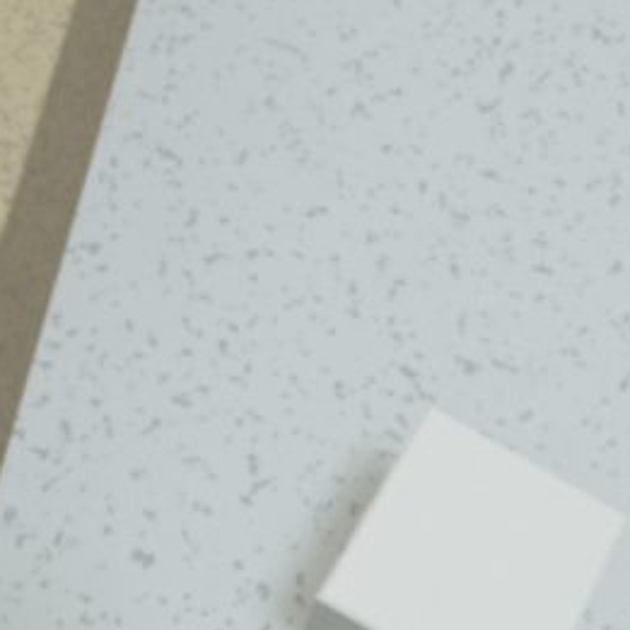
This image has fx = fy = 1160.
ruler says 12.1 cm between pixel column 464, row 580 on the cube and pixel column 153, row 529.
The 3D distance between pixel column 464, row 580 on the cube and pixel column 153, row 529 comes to 12.1 cm.
